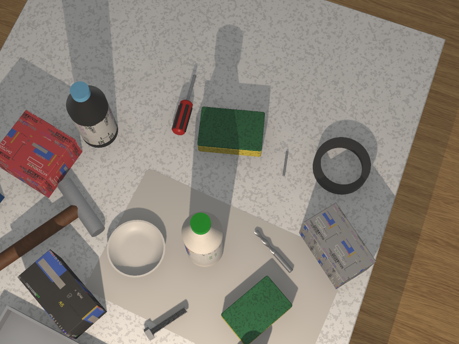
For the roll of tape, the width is 10 cm.
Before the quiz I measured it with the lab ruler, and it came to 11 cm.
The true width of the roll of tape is 11 cm.
